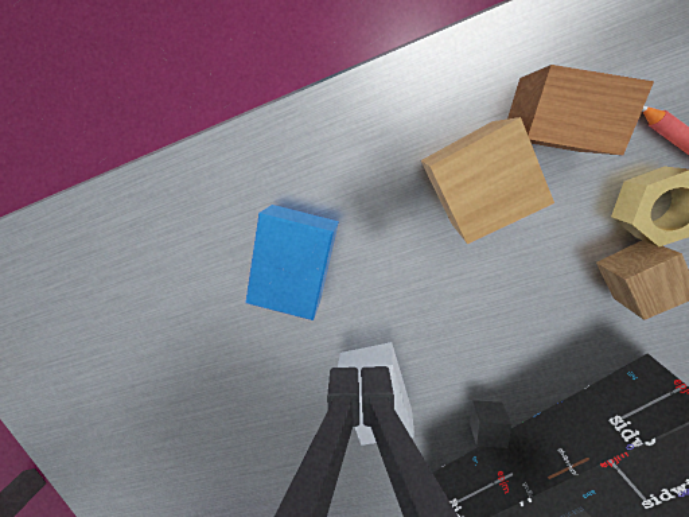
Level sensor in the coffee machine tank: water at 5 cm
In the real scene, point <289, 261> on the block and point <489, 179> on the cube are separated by 12.3 cm, point to point.
